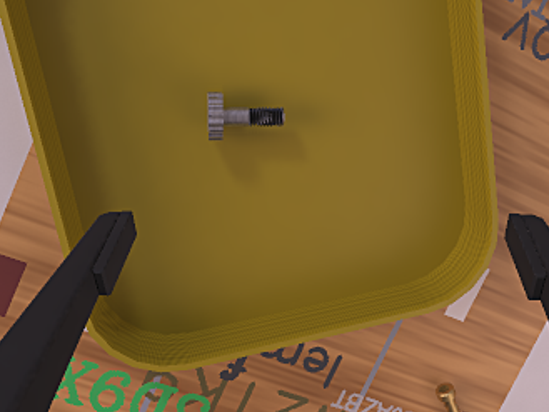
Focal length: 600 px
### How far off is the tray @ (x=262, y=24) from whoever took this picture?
Maybe 23.8 cm.

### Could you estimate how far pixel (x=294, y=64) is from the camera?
It's 24.3 cm away.

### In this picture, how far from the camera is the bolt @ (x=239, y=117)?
I'd say 23.3 cm.

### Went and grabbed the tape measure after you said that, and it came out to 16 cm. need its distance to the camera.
The answer is 16 cm.

